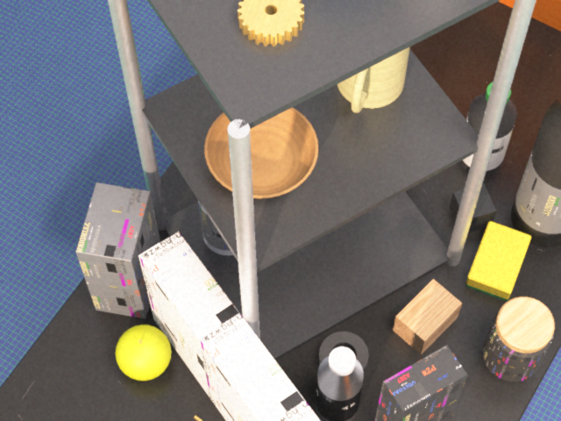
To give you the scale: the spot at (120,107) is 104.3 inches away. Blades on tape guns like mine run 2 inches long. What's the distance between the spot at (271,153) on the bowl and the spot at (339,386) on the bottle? ~11.6 inches
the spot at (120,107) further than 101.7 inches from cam yes
